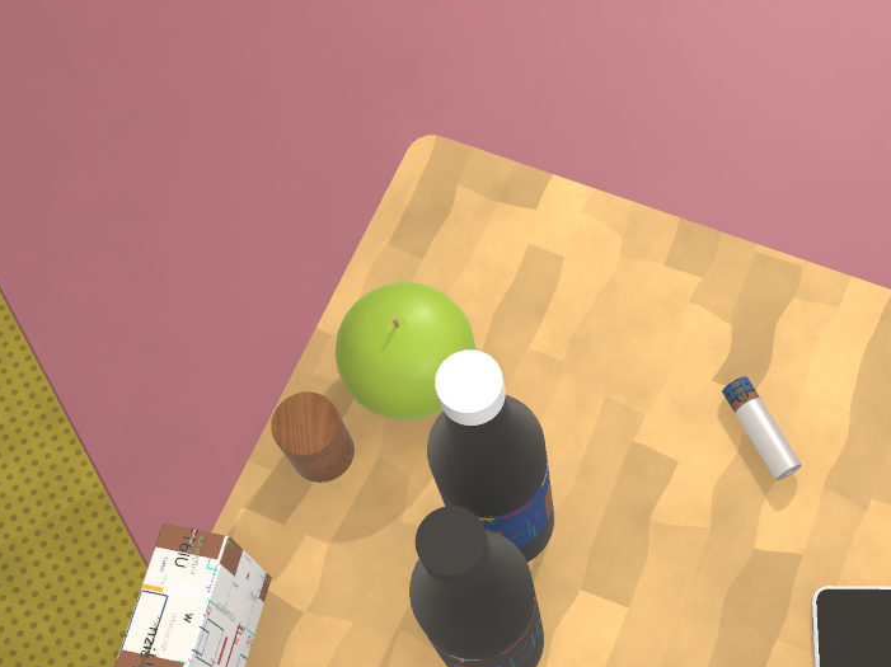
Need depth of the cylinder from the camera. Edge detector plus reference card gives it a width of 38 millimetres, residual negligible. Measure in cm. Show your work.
Physical size ≈ 3.8 cm (given)
Edge pixels: (285, 455), (341, 418)
Size in pixels = √((341 - 285)² + (455 - 418)²) = 67 px
Focal length ≈ 1340 px
Depth = focal length · physical size / size in pixels = 1340 · 3.8 / 67 = 76.0 cm
